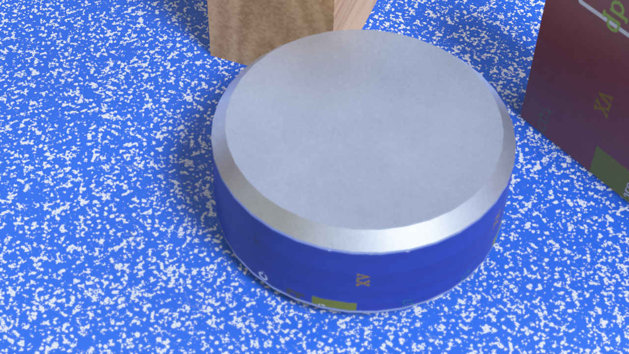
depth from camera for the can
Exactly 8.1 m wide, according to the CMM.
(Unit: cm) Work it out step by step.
8.1 m can't be right, so I'll go by the picture.
Real size ~ 8.1 cm
Endpoints: (213, 171), (512, 171)
Apparent size = 512 - 213 = 299 px
Focal length ~ 1170 px
Distance = focal length * real size / apparent size = 1170 * 8.1 / 299 = 31.7 cm
